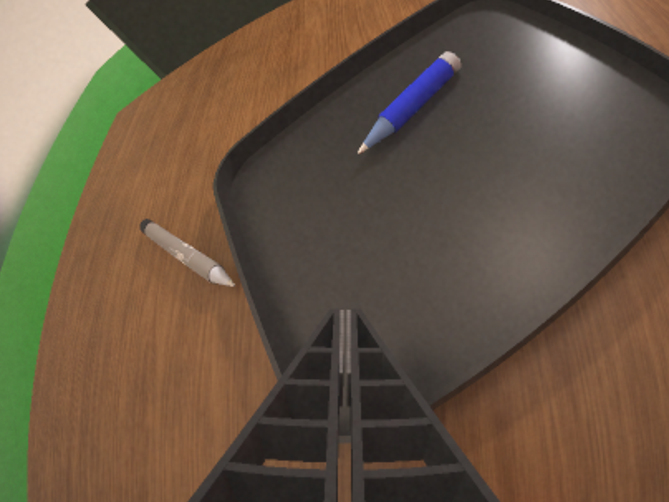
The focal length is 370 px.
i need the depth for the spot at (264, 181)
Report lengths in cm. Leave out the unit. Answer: 24.8
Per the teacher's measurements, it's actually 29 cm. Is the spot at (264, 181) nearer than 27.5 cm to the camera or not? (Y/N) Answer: N
